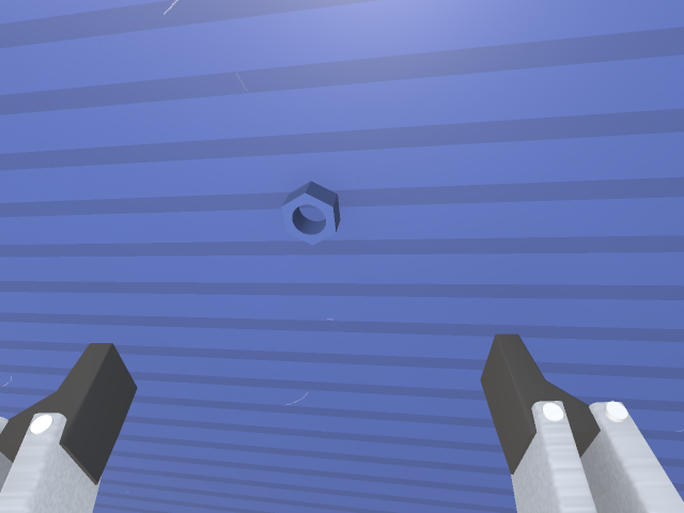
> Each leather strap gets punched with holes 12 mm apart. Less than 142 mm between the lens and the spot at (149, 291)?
No
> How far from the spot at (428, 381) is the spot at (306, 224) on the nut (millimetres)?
87 mm
